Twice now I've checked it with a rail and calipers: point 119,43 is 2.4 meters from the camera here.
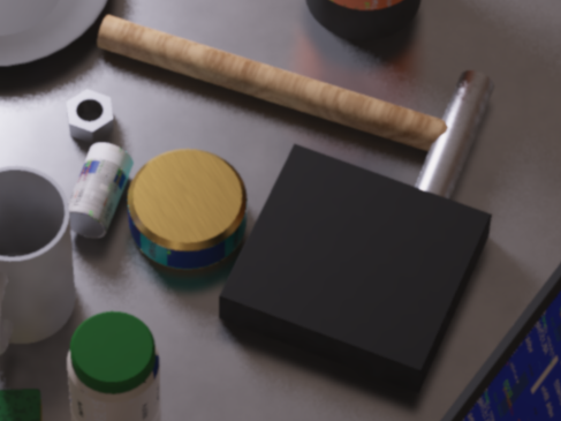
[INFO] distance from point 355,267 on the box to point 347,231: 0.03 meters
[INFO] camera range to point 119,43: 2.4 meters
